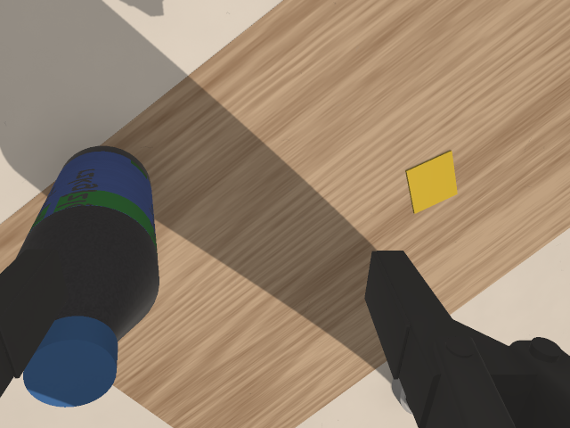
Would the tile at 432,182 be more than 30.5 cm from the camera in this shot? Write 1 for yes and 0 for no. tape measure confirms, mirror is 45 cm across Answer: 1
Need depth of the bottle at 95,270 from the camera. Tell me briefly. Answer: The bottle at 95,270 is at a depth of 16.6 cm.
